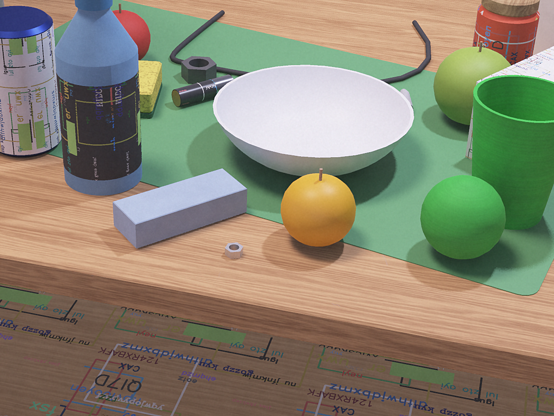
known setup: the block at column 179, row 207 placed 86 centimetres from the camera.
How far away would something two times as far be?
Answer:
172 centimetres
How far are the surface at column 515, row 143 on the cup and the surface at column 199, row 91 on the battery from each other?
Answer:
35 centimetres
